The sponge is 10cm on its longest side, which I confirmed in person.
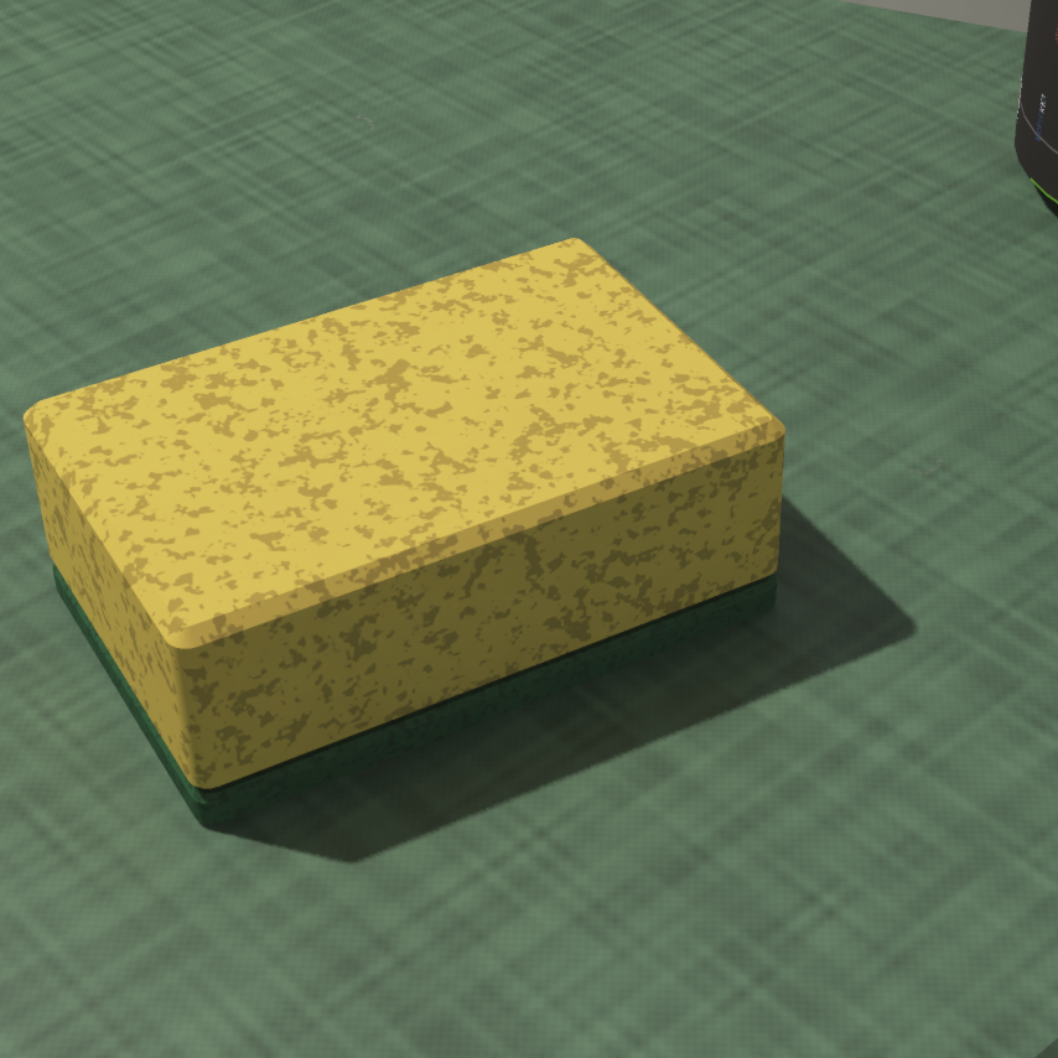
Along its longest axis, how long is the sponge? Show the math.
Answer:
Actual size ~ 10.0 cm (as stated)
Answer: 10.0 cm
